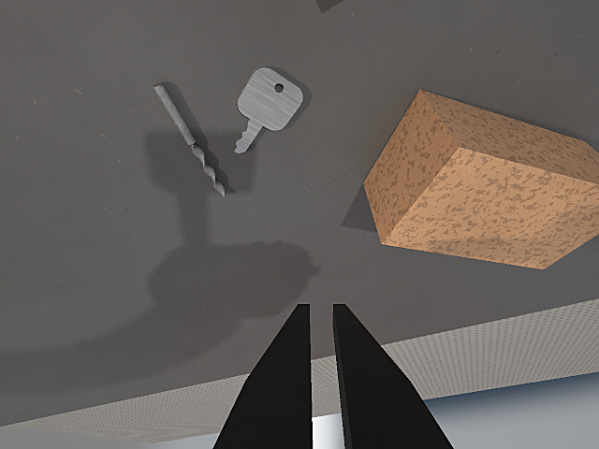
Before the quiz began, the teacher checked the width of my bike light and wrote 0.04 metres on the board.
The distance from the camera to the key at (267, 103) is 0.136 metres.
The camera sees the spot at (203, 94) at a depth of 0.134 metres.
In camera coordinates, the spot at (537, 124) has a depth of 0.157 metres.
